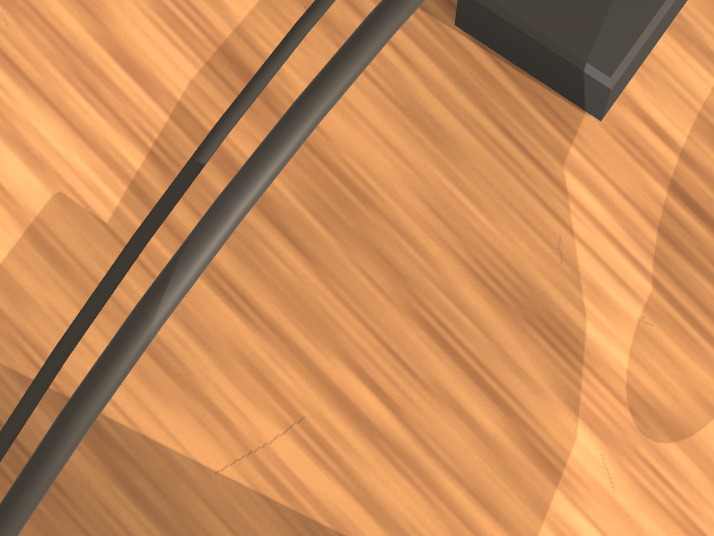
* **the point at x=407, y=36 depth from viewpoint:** 0.711 m.
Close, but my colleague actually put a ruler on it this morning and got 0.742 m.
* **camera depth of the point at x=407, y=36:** 0.742 m.
